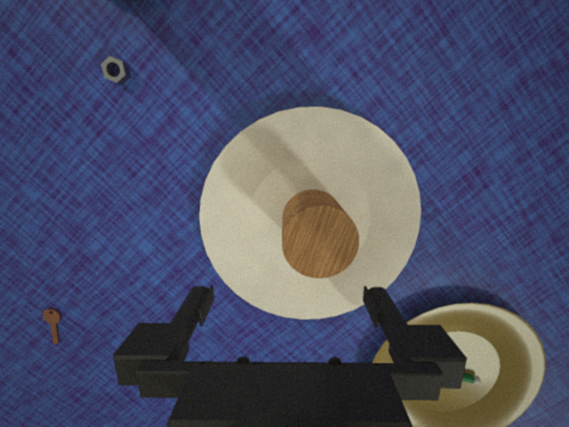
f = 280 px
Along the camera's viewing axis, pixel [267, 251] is 30.4 centimeters out.
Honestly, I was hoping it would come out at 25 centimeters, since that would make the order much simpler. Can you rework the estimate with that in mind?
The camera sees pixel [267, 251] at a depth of 30.4 centimeters.
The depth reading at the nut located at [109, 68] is 25.6 centimeters.
